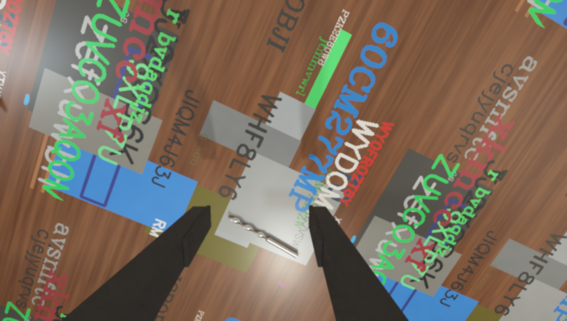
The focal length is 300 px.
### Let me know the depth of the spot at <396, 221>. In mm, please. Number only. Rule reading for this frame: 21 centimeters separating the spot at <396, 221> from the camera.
210

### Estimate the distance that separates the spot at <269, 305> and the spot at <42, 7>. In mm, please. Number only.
243

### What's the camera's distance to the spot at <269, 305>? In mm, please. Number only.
225

